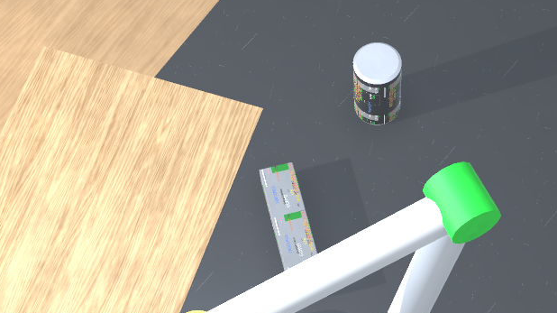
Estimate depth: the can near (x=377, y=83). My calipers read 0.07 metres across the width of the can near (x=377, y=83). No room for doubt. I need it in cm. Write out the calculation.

Actual size ≈ 7.0 cm (your figure)
Edges: (353, 83), (400, 83)
Size in the image = 400 - 353 = 47 px
Focal length ≈ 1530 px
Depth = focal length * actual size / size in the image = 1530 * 7.0 / 47 = 227.9 cm
